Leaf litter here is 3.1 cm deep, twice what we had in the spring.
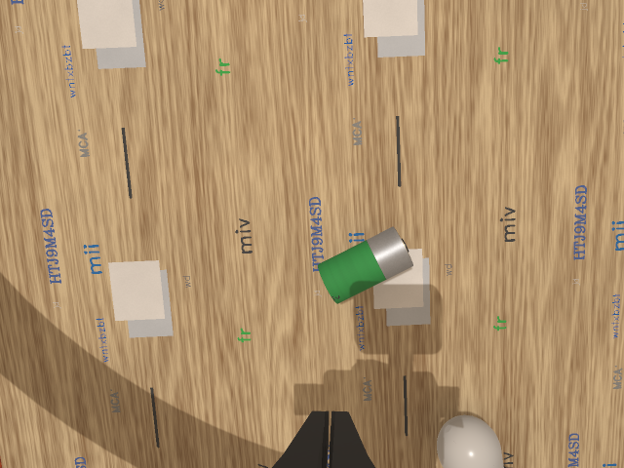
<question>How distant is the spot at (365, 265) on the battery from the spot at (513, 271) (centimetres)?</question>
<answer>9.8</answer>
